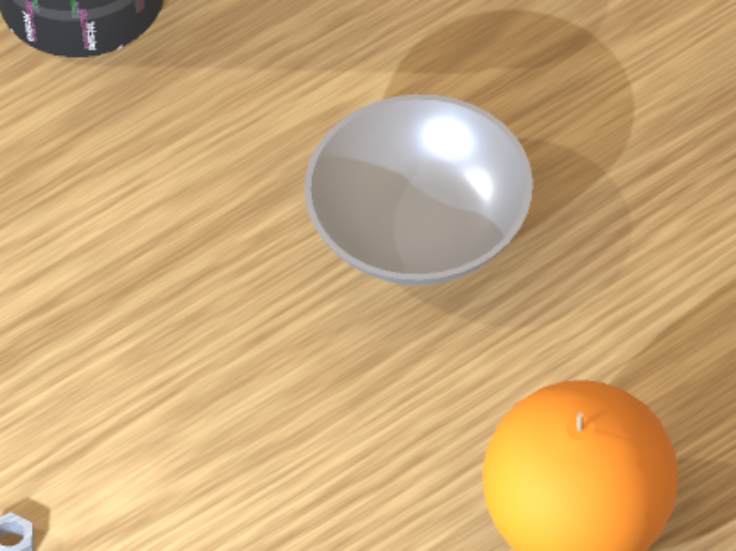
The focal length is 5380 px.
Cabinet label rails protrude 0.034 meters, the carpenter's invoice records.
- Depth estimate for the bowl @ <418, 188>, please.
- 2.44 meters.
